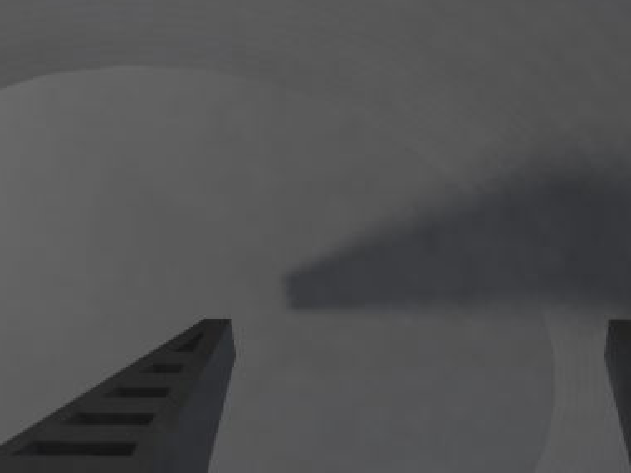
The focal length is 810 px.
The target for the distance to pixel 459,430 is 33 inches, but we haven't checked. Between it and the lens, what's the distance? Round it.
about 7 inches
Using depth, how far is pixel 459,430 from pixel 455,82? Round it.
about 3 inches
